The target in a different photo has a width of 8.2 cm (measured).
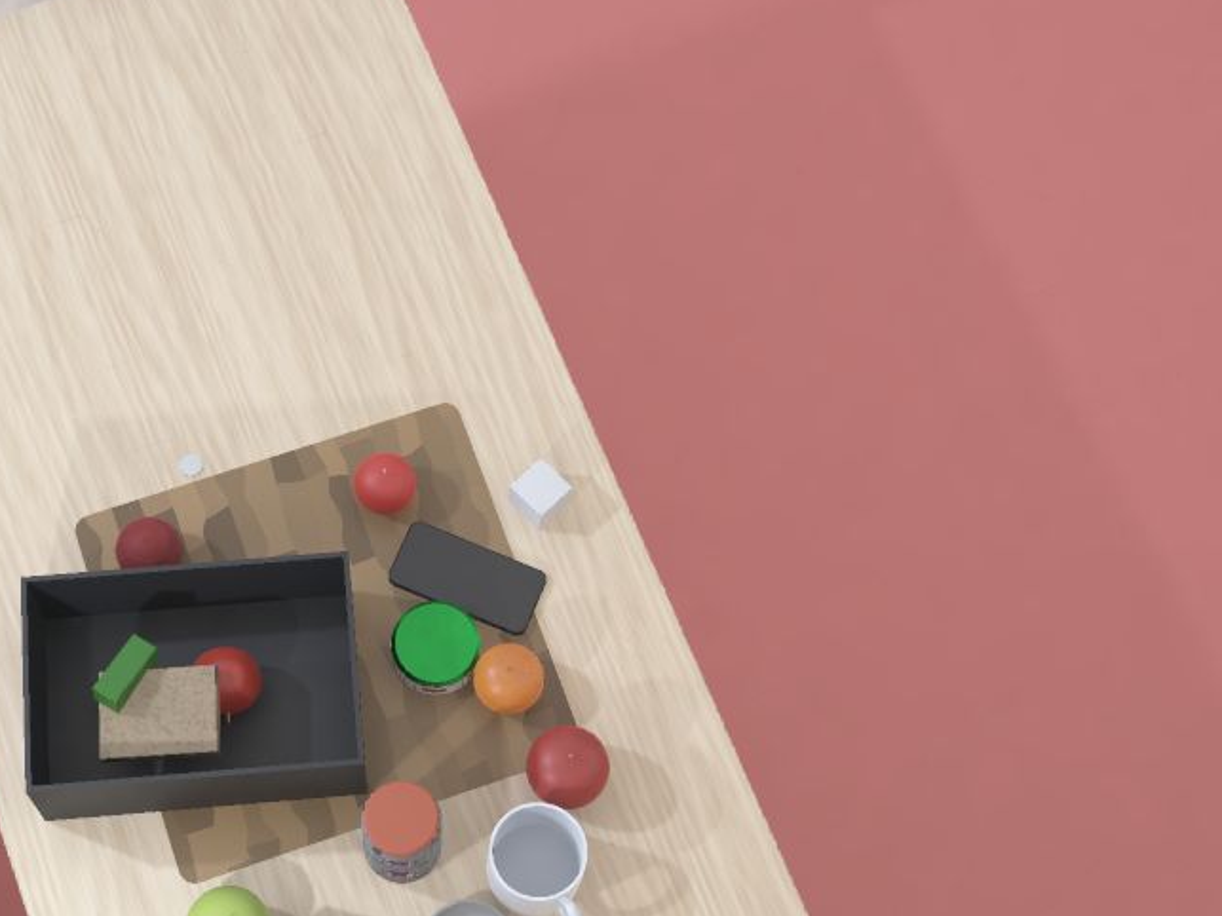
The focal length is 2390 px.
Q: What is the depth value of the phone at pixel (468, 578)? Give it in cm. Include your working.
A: Actual size ~ 6.4 cm
Edges: (456, 605), (480, 545)
Apparent size = sqrt((480 - 456)**2 + (605 - 545)**2) = 65 px
Depth = focal length * actual size / apparent size = 2390 * 6.4 / 65 = 235.3 cm
